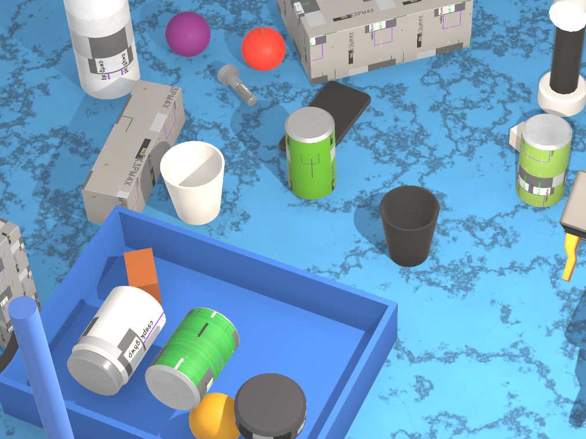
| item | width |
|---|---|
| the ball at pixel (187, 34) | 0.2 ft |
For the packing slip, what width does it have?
0.2 ft

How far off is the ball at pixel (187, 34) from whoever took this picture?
6.9 ft

